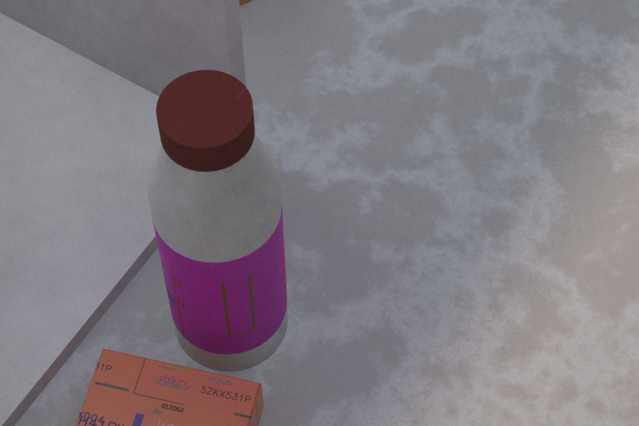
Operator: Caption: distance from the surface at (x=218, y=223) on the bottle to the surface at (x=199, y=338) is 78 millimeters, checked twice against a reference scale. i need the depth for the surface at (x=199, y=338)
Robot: 509 millimeters.
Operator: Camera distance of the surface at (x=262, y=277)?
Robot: It's 478 millimeters away.
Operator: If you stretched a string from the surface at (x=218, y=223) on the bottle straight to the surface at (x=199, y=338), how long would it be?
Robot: 78 millimeters
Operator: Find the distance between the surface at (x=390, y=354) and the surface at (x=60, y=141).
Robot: It comes to 159 millimeters.
